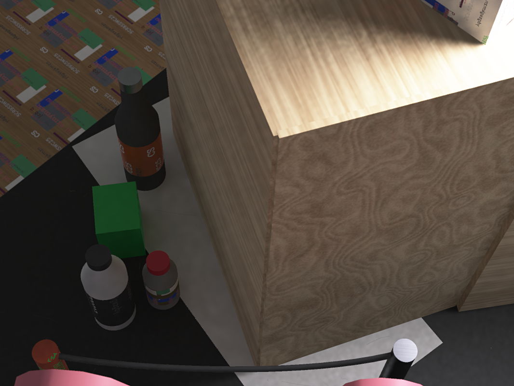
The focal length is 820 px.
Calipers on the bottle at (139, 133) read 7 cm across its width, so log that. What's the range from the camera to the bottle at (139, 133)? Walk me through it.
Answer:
True size = 7.0 cm (from the question)
Opposite edges: (116, 133), (159, 124)
Size in the image = √((159 - 116)² + (133 - 124)²) = 44 px
Depth = focal length · true size / size in the image = 820 · 7.0 / 44 = 130.5 cm
